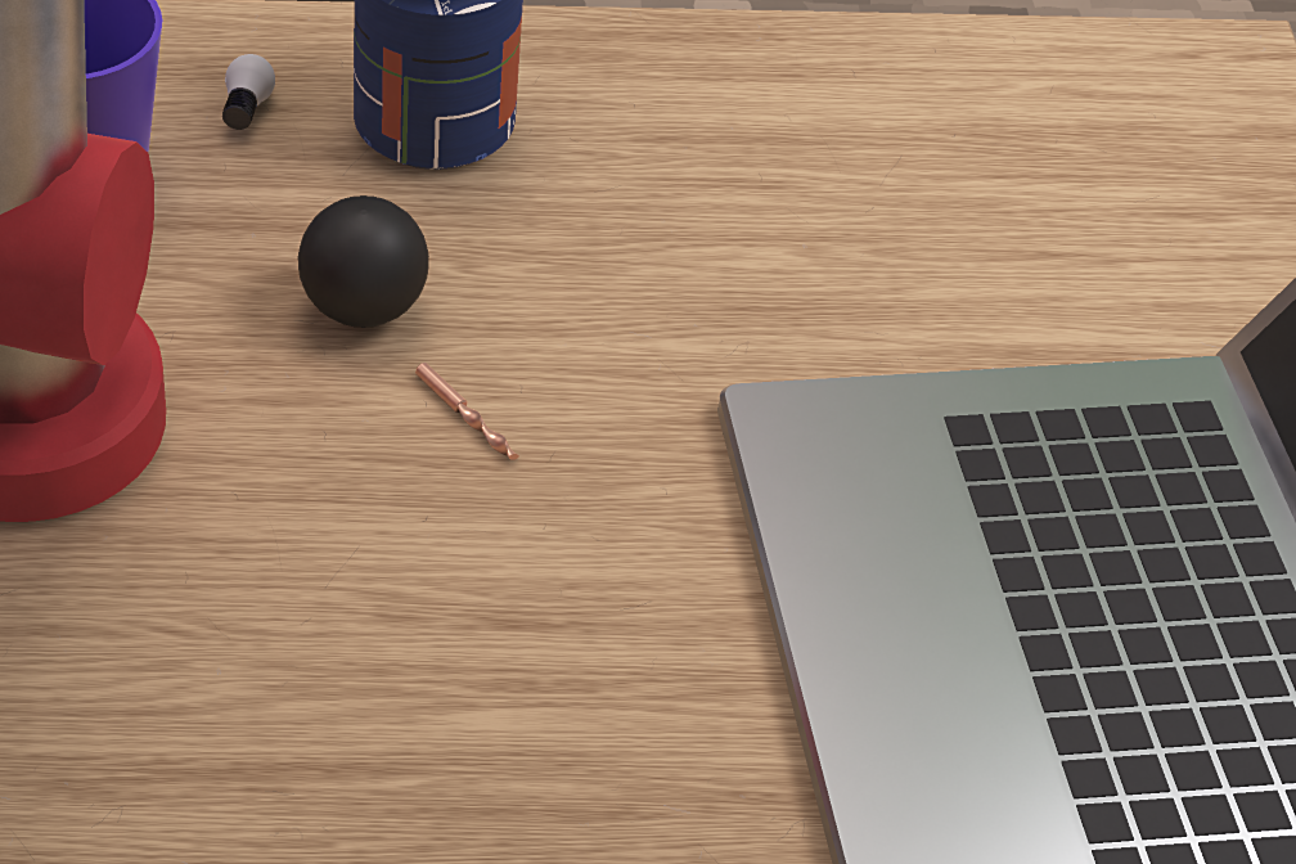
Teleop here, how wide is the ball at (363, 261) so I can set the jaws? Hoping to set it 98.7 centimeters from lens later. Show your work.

Distance ≈ 101.9 cm
Edges: (298, 261), (428, 261)
Span in the image = 428 − 298 = 130 px
Focal length ≈ 2470 px
Physical span = distance × span in the image ÷ focal length = 101.9 × 130 ÷ 2470 = 5.4 cm
